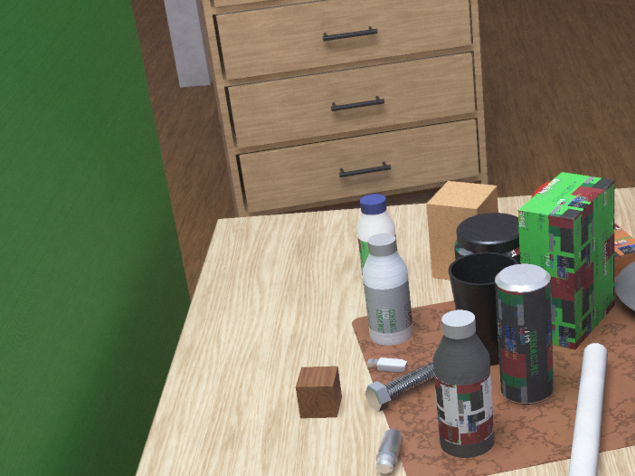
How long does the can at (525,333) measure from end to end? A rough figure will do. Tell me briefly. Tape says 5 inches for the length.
5 inches end to end.
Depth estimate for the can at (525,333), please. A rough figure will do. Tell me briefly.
The depth is 41 inches.
